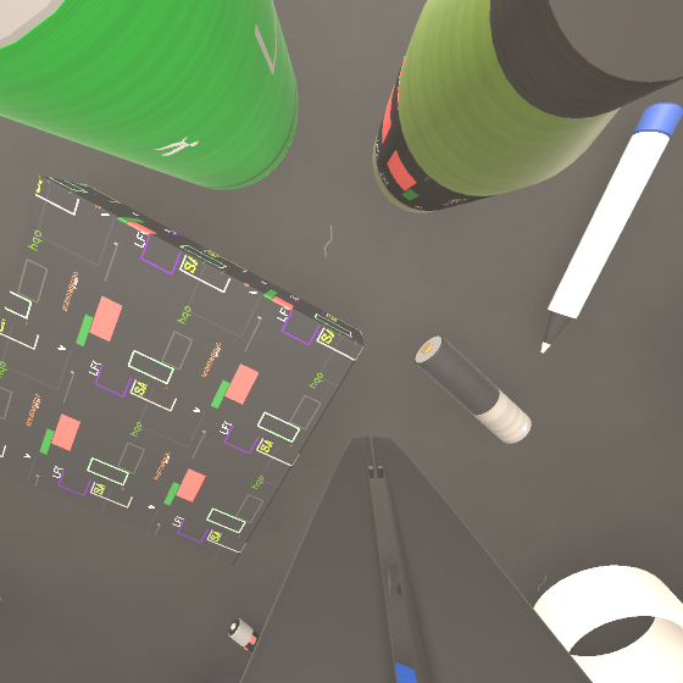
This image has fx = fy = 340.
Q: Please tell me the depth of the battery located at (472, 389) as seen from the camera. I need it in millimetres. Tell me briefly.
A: The camera is 161 mm from the battery located at (472, 389).
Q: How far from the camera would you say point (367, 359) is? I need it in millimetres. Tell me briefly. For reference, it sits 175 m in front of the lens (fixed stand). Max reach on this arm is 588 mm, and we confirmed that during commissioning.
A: 175 m can't be right. It looks like about 175 mm.
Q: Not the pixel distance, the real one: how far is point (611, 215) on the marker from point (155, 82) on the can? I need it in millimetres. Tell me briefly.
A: I get 169 mm.
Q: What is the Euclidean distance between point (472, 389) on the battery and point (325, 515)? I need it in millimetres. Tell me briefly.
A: About 106 mm, straight-line.
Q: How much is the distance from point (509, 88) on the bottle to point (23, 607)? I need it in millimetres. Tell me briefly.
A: Estimated: 367 mm.
